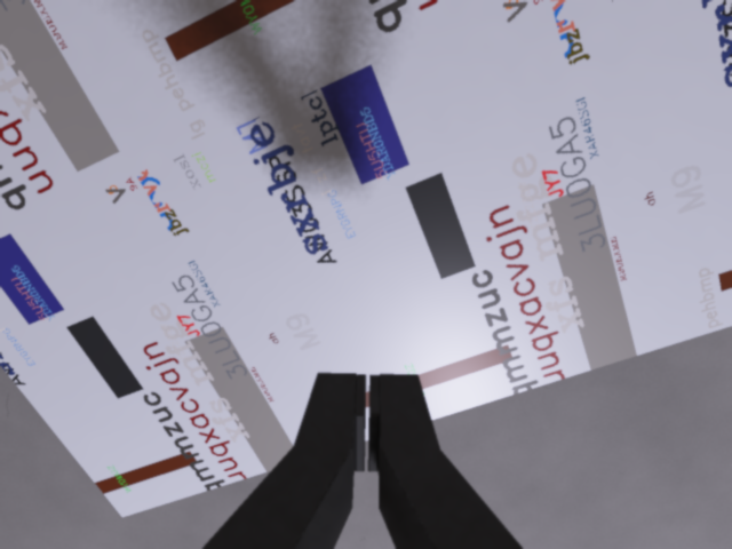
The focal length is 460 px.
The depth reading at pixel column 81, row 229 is 17 cm.
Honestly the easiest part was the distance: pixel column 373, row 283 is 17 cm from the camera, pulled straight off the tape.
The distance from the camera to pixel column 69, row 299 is 17.7 cm.
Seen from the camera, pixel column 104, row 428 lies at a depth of 19.9 cm.
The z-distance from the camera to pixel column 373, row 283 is 17 cm.
